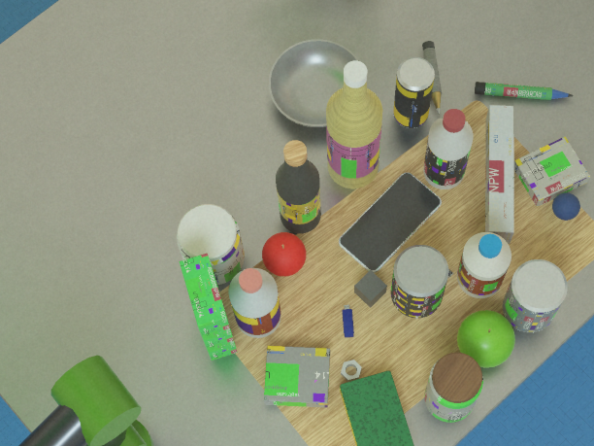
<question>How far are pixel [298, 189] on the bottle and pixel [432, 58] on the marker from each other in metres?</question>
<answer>0.36 m.</answer>
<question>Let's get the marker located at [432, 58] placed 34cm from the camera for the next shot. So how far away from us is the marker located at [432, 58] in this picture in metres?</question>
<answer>1.87 m.</answer>
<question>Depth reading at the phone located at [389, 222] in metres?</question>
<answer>1.79 m.</answer>
